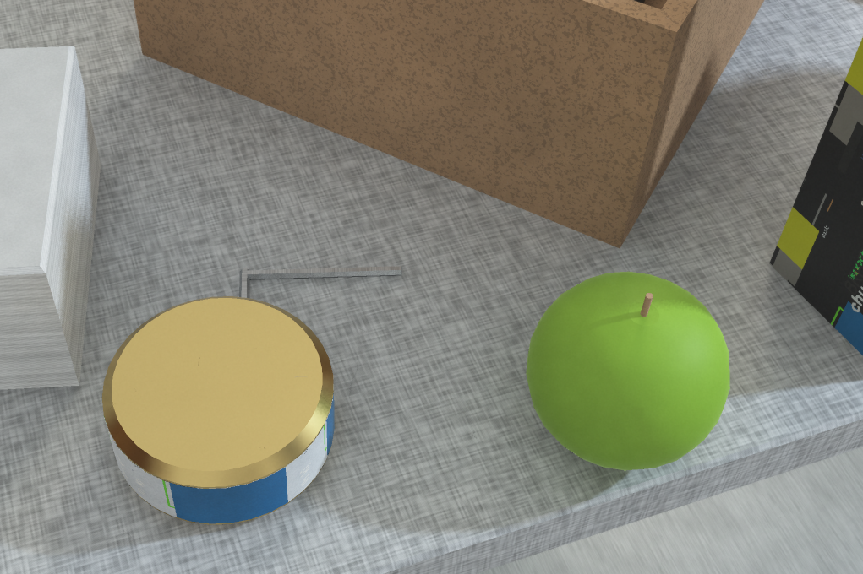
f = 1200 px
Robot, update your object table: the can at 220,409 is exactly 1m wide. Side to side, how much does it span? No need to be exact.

That 1m doesn't fit this picture. I'd estimate 0.08m.

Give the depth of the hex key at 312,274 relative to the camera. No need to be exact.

roughly 0.51m

